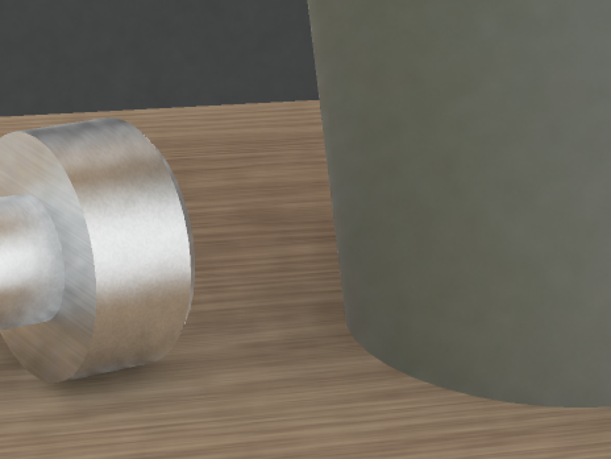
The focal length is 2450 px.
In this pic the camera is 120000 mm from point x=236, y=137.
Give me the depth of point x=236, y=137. That 120000 mm doesn't fit this picture. I'd estimate 483 mm.
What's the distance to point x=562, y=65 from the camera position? 343 mm
